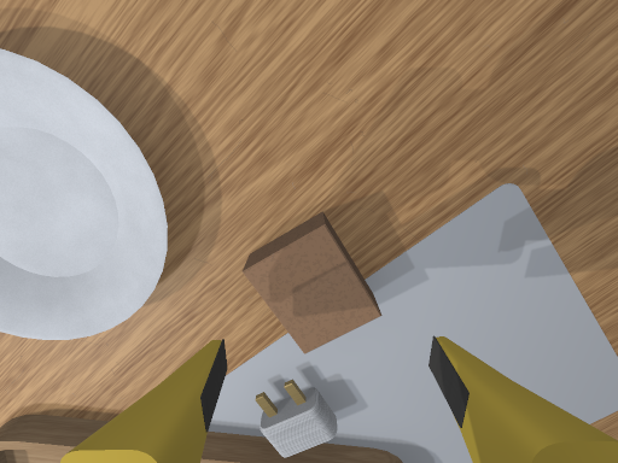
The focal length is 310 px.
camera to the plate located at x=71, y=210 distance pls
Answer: 16.5 centimetres, roughly.
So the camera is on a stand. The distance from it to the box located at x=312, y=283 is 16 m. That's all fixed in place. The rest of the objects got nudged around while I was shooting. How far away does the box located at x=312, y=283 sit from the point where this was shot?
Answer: Roughly 15.8 centimetres. The 16 m figure must have the wrong number or unit.
